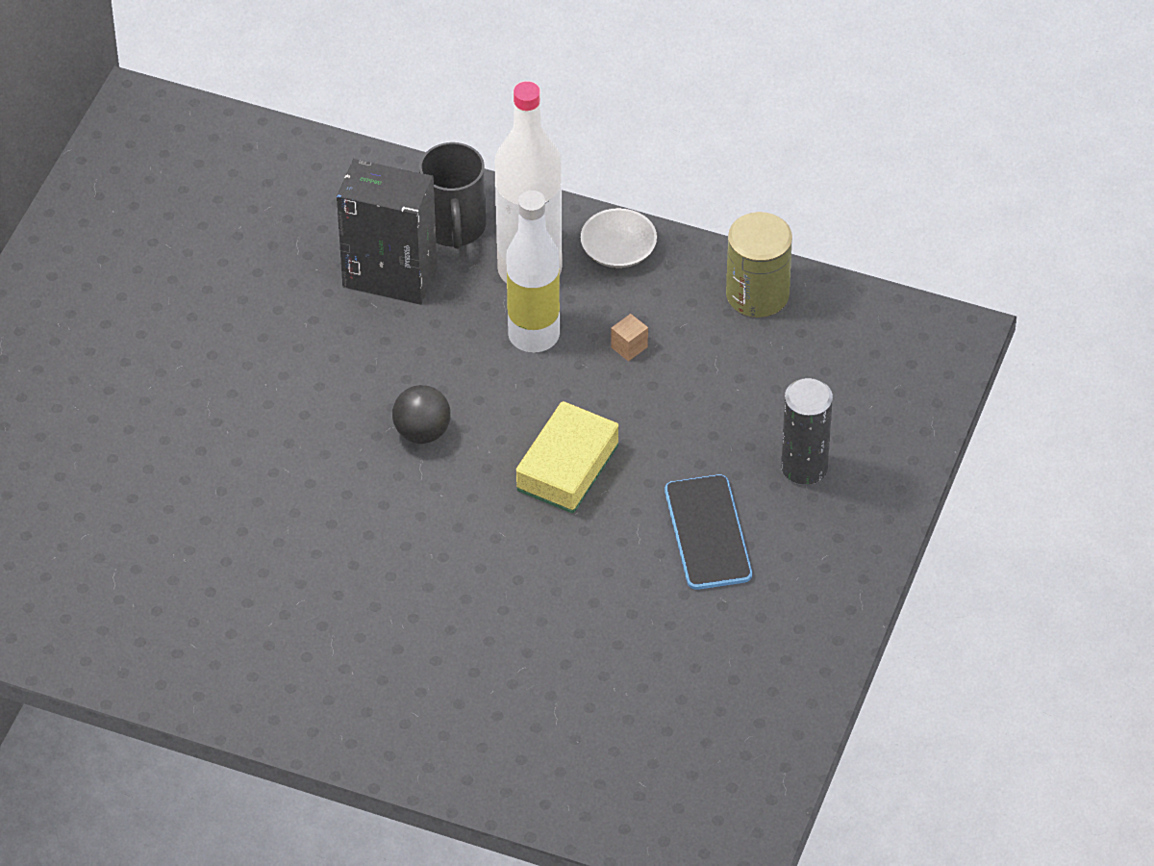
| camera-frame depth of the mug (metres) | 5.12 |
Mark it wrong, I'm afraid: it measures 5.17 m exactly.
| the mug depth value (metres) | 5.17 |
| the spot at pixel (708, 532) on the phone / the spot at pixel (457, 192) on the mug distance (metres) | 0.53 |
